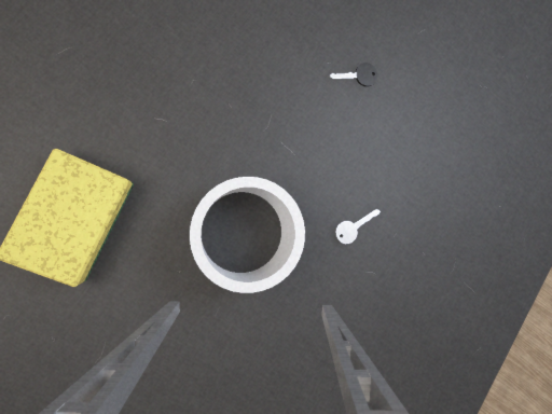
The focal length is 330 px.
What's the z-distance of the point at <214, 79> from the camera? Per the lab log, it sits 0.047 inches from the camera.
Roughly 12.1 inches. The 0.047 inches figure must have the wrong number or unit.
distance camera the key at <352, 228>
13 inches
